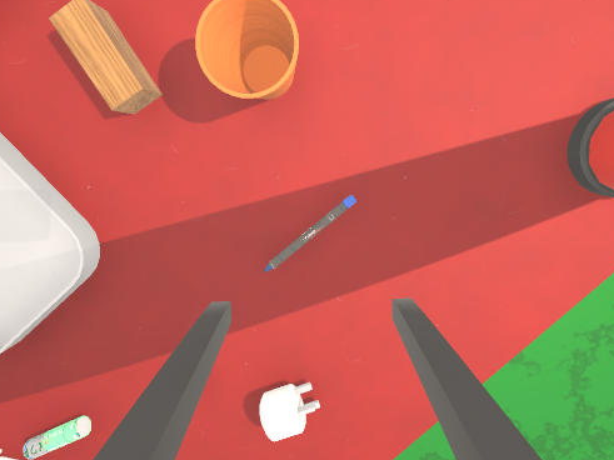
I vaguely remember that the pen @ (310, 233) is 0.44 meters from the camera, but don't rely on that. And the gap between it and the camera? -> About 0.353 meters.
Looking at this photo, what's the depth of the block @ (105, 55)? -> About 0.294 meters.
